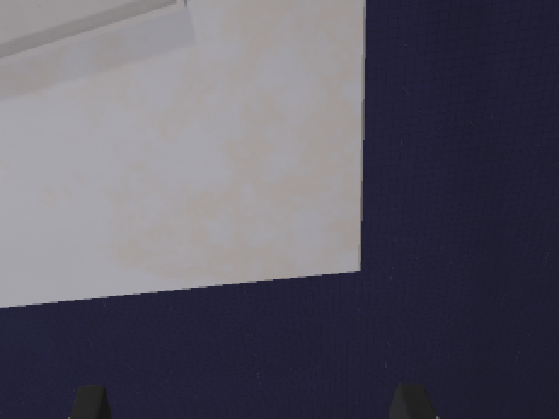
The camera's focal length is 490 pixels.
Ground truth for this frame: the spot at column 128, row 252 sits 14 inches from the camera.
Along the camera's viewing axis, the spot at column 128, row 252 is 14 inches out.
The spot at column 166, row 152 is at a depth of 12.3 inches.
